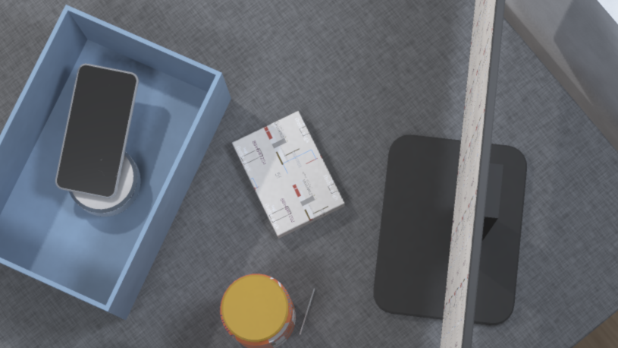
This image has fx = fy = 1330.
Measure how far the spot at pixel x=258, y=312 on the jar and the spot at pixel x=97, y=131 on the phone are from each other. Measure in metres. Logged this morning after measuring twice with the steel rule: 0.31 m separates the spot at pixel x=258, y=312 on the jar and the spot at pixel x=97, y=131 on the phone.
0.31 m
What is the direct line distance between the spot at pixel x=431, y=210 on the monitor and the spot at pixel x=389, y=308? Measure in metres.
0.13 m
